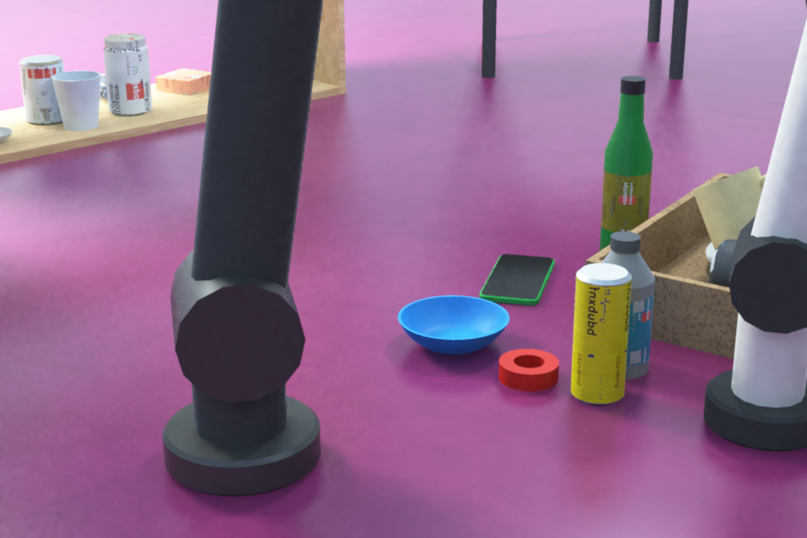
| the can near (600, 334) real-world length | 0.14 m |
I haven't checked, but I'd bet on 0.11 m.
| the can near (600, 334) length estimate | 0.14 m |
